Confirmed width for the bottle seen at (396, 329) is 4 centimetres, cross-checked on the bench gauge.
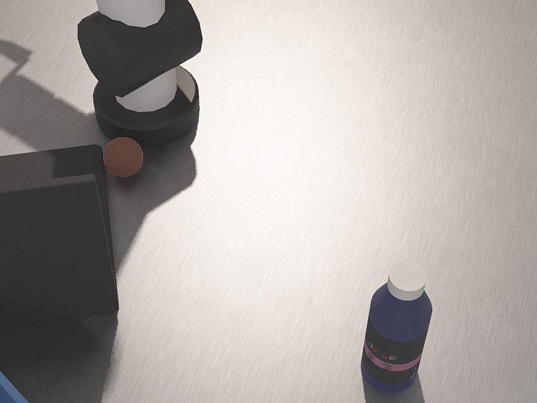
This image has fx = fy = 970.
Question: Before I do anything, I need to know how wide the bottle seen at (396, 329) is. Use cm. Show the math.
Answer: Actual size = 4.0 cm, as given
No estimate is needed, so the answer is 4.0 cm.
